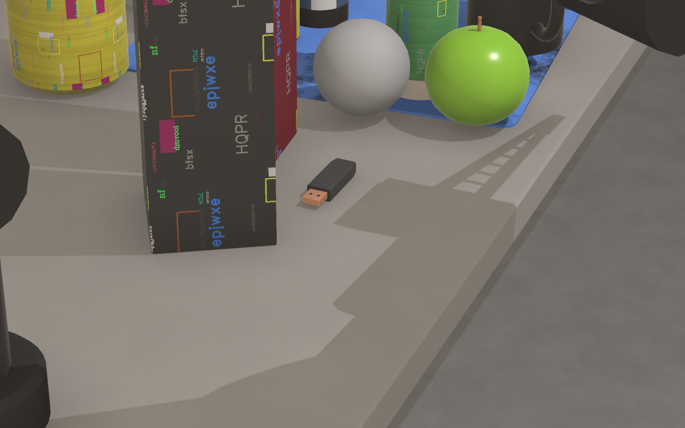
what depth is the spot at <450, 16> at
about 46 inches

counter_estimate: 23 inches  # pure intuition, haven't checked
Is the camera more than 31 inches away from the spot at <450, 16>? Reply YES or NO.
YES

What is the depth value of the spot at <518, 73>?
about 44 inches

